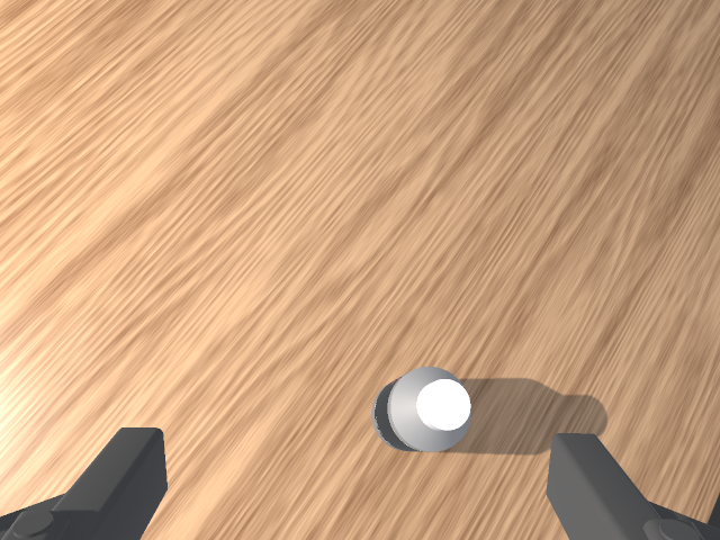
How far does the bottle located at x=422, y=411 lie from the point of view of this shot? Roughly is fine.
32 centimeters.

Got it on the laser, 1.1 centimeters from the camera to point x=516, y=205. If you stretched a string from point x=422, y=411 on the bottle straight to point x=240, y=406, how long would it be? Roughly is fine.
16 centimeters.

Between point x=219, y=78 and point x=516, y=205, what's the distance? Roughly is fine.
30 centimeters.

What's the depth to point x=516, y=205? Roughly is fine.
It looks closer to 50 centimeters, so I'd double-check that 1.1 centimeters.

